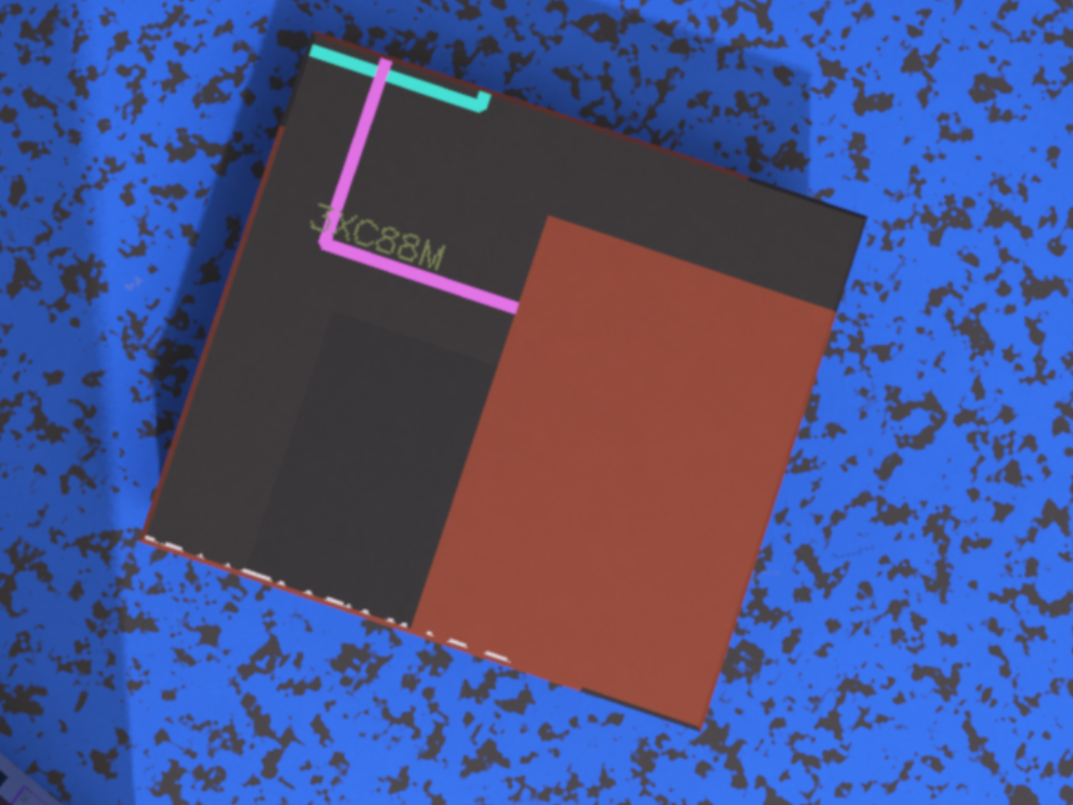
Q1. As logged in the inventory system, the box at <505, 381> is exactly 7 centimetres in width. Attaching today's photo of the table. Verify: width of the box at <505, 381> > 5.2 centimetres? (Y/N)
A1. Y.

